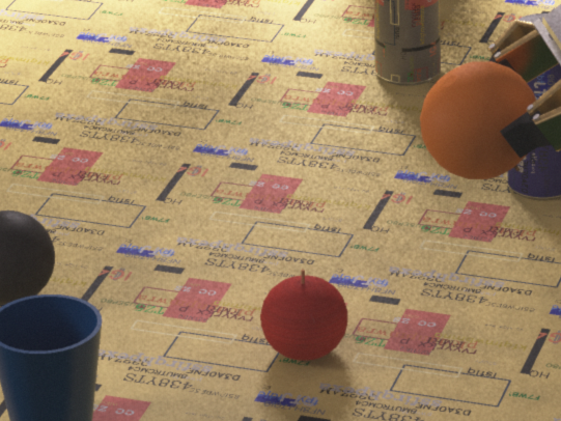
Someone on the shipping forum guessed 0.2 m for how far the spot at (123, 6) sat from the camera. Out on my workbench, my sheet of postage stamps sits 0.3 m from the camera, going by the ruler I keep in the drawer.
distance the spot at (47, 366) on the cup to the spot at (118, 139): 0.4 m
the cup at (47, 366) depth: 2 m
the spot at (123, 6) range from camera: 2.6 m
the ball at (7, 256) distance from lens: 2.2 m
